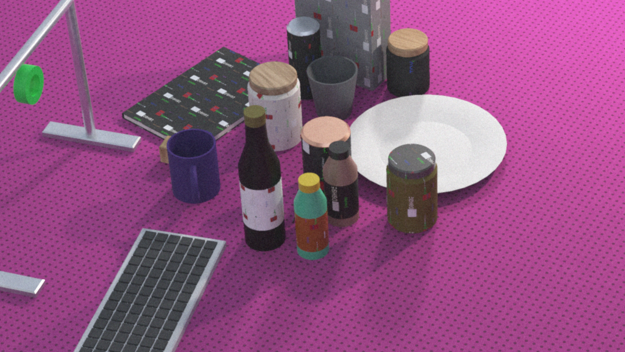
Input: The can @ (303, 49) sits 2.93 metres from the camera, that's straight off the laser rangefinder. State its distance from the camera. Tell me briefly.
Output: Depth: 2.93 metres.
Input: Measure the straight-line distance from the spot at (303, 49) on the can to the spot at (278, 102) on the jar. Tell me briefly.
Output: Straight line: 0.16 metres.
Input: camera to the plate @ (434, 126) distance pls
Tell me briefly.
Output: 2.92 metres from the camera.
